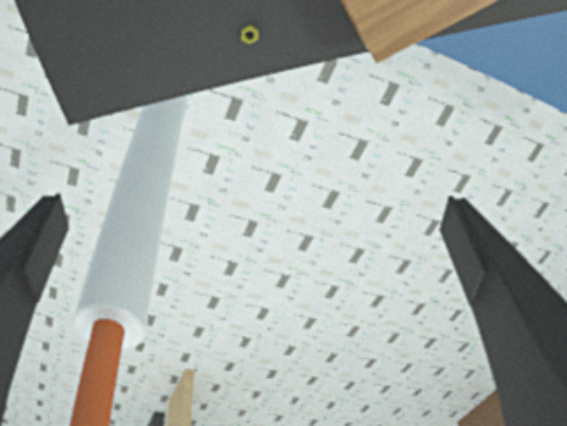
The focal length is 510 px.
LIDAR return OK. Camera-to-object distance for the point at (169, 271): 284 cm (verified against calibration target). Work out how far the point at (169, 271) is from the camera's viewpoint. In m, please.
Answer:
2.84
